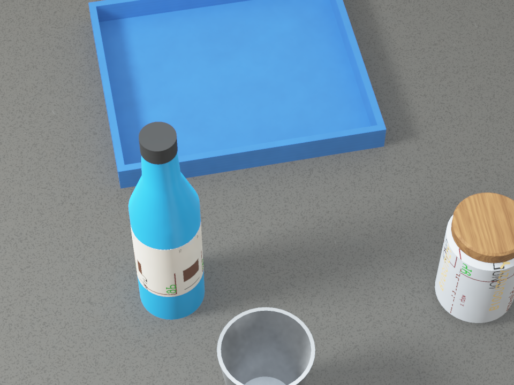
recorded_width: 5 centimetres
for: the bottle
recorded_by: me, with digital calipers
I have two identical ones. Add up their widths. 10 centimetres
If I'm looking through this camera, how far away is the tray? 116.3 centimetres
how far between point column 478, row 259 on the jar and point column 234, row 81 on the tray 31.8 centimetres
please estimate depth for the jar 94.8 centimetres
